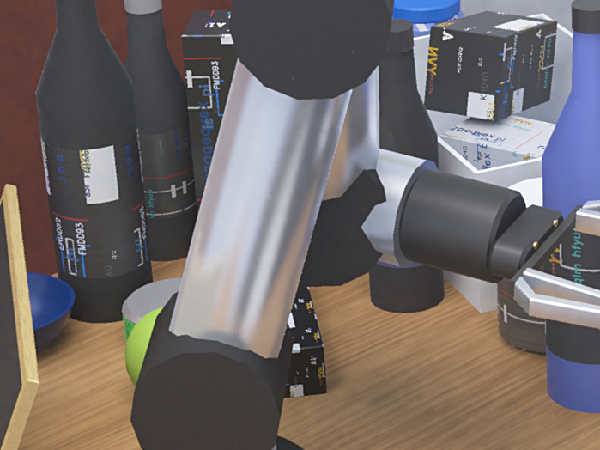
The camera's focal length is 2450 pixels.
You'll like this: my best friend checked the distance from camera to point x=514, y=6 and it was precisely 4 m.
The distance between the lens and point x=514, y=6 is 4 m.
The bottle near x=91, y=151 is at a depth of 1.51 m.
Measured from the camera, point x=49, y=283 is 1.56 m away.
